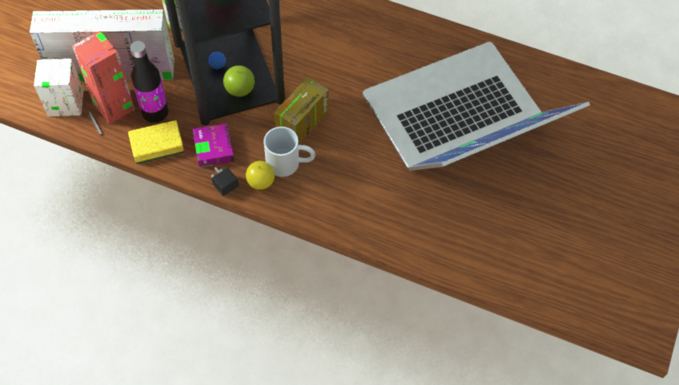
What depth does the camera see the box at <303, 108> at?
2.01 metres.

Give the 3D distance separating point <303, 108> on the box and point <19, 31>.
0.74 metres.

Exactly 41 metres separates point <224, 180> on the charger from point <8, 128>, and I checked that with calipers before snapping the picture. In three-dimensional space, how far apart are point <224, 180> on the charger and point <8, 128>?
I think there's been a mix-up: it looks like 1.14 metres, not 41 metres.

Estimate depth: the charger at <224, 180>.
1.98 metres.

